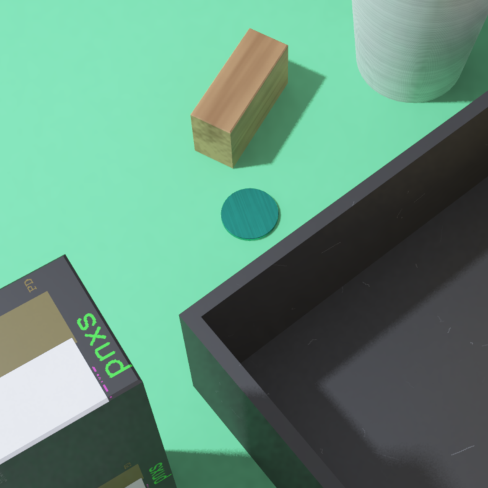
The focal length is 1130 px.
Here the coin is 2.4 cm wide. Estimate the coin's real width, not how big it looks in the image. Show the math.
Real size = 2.4 cm (your figure)
No estimate is needed, so the answer is 2.4 cm.
